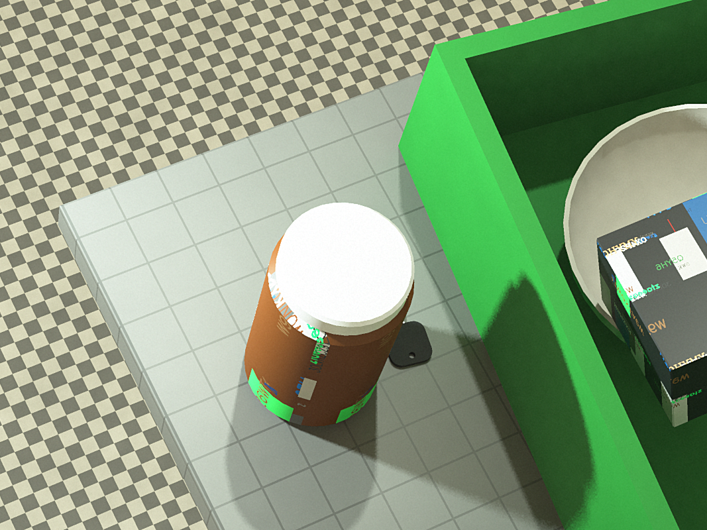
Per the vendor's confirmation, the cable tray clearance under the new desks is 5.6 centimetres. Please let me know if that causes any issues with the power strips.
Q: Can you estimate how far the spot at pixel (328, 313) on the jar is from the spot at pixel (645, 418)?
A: Between the spot at pixel (328, 313) on the jar and the spot at pixel (645, 418), the distance is 25.3 centimetres.
